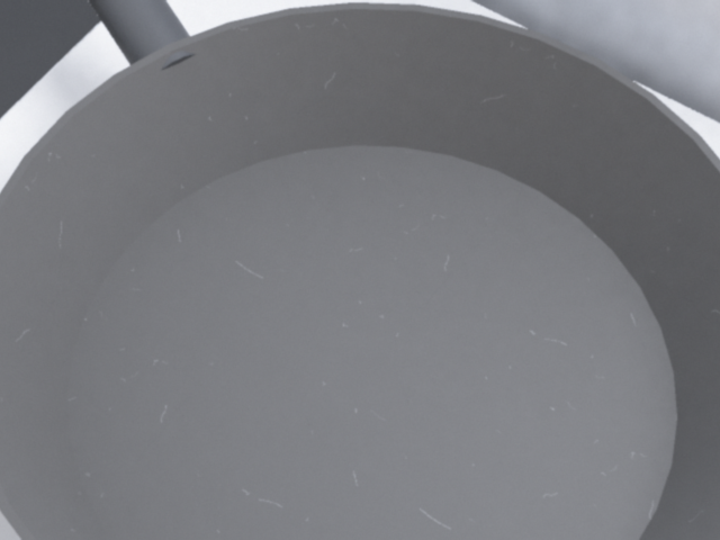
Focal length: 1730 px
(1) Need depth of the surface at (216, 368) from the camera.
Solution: 533 mm.
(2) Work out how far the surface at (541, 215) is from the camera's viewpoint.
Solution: 570 mm.
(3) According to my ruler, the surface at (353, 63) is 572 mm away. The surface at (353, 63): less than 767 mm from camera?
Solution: Yes.
